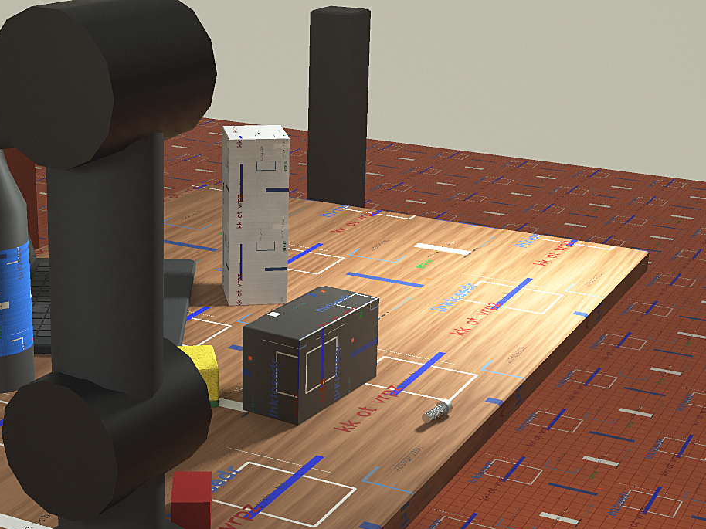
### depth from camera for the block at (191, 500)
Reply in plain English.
1135 mm, roughly.

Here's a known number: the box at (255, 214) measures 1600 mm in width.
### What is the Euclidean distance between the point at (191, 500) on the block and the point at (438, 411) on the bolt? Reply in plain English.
About 320 mm.

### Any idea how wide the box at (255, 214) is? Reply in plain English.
1600 mm can't be right. It looks like about 78 mm.

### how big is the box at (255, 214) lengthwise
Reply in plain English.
That's around 213 mm.

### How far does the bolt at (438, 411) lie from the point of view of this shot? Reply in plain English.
Its depth is about 1359 mm.

